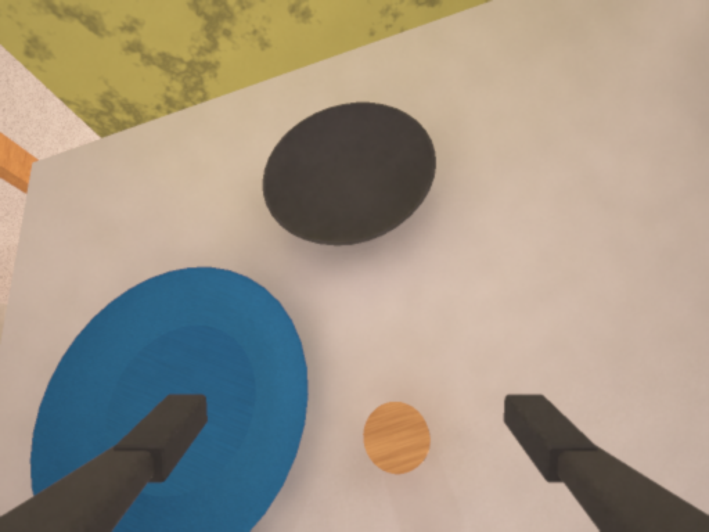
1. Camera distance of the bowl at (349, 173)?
approx. 375 millimetres
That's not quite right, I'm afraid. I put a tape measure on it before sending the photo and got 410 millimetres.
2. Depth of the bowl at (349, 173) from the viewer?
410 millimetres
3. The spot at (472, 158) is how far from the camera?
approx. 395 millimetres
